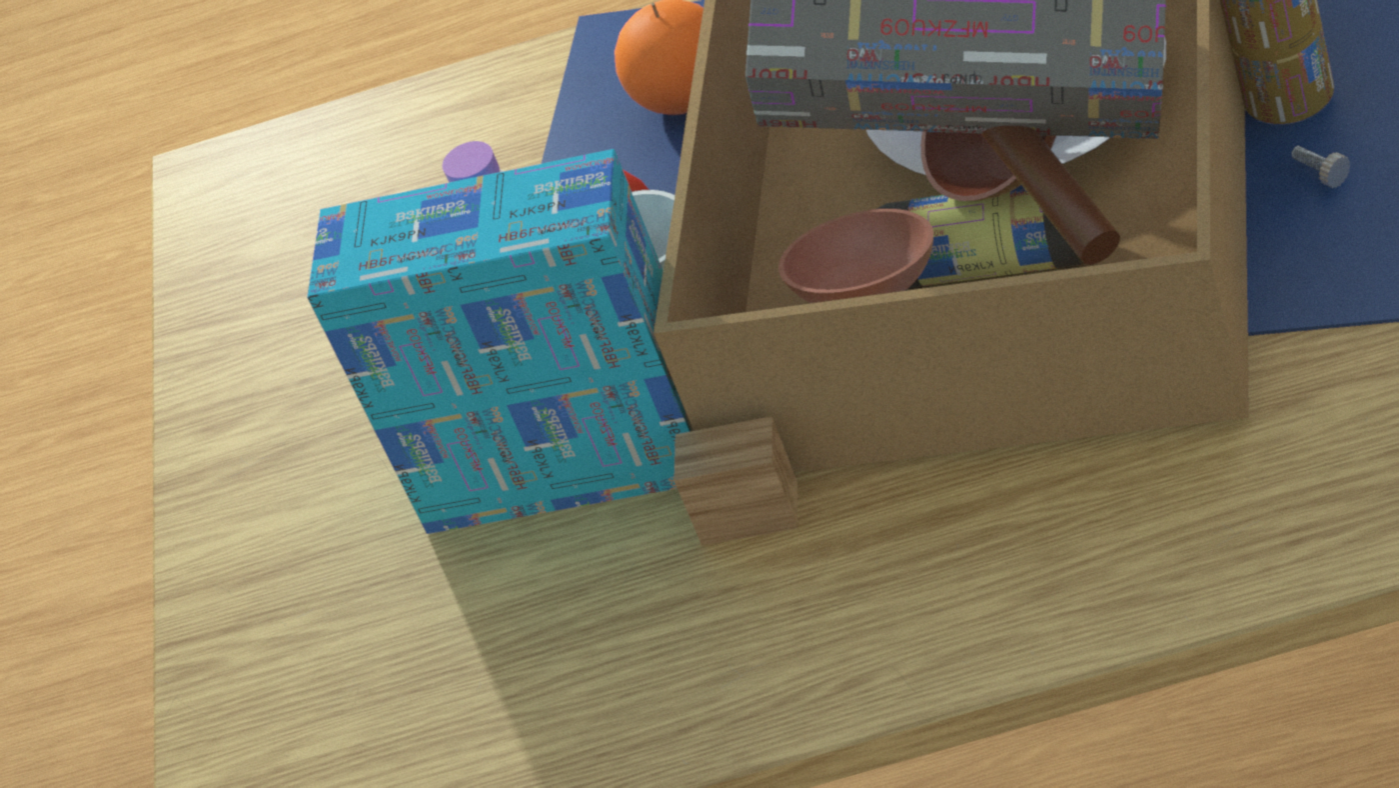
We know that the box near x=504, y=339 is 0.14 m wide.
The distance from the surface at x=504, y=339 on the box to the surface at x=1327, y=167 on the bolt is 0.39 m.
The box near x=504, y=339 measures 0.14 m across.
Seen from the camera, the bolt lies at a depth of 1.54 m.
